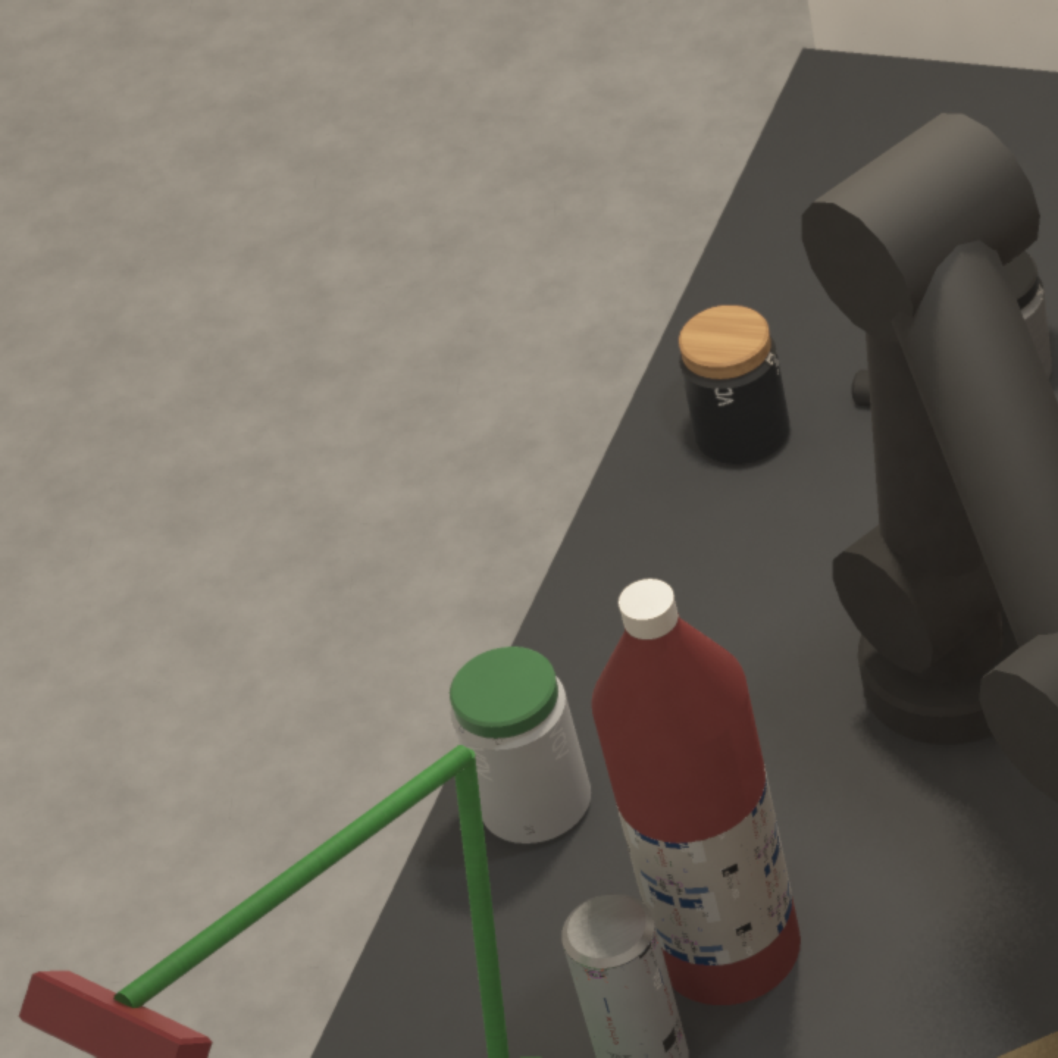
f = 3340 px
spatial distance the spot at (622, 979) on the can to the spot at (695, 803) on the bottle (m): 0.11
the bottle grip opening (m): 0.09
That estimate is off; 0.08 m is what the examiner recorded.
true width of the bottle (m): 0.08
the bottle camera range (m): 1.73
